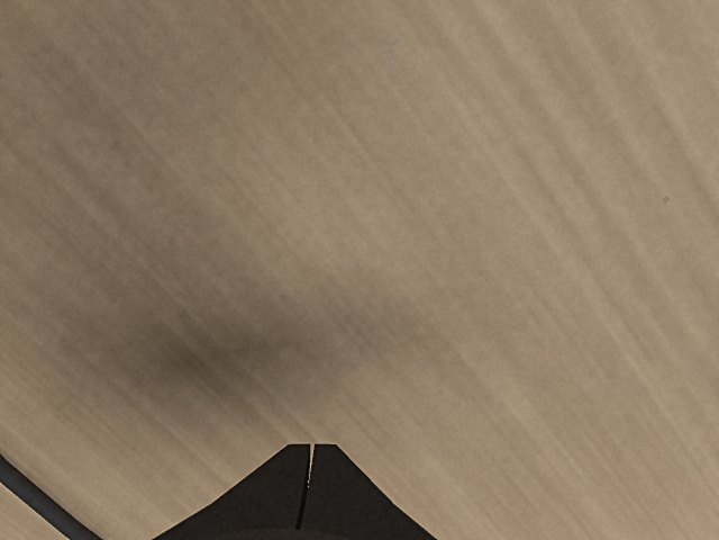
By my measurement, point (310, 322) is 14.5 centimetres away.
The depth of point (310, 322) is 14.5 centimetres.
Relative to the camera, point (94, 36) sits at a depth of 12 centimetres.
